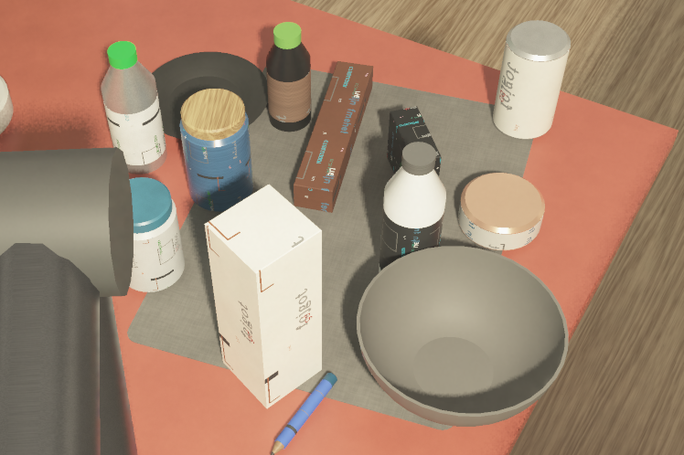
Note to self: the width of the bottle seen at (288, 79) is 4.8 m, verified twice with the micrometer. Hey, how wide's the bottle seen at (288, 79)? It looks closer to 4.8 centimetres, so I'd double-check that 4.8 m.
